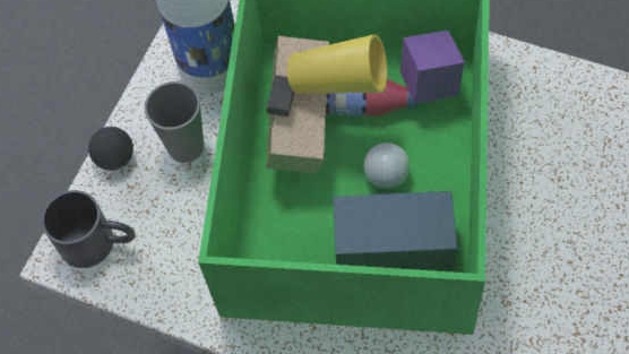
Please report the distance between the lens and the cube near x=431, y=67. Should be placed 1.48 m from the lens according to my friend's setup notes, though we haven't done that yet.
About 1.31 m
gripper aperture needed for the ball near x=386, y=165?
About 0.05 m
